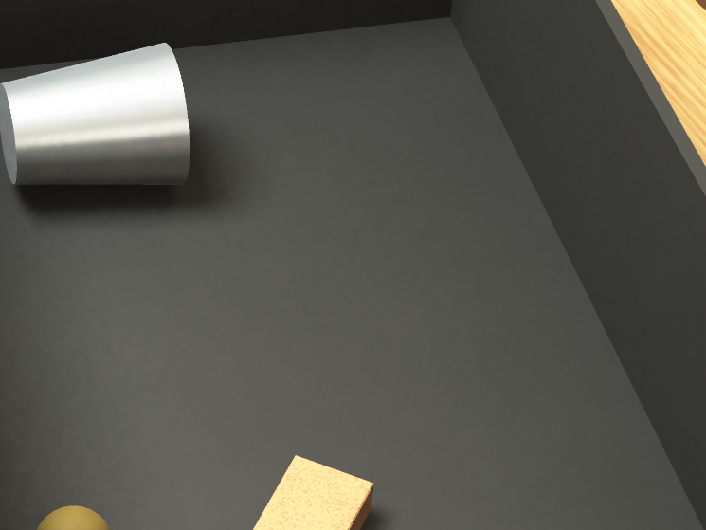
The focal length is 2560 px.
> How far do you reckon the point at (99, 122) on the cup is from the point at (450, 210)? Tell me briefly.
Straight line: 0.7 feet.
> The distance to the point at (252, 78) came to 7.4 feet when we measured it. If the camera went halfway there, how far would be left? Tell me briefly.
Going by the figure you gave, it's 3.7 feet.
